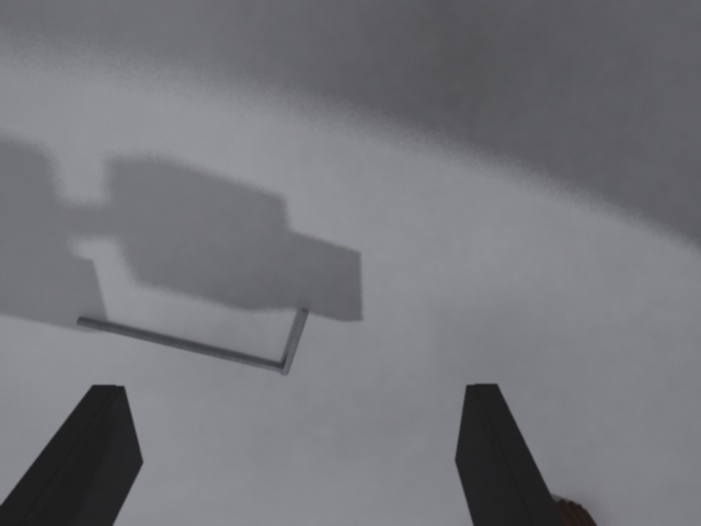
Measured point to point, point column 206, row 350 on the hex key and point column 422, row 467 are 10 cm apart.
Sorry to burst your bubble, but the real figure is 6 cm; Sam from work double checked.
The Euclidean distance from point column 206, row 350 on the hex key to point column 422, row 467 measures 6 cm.
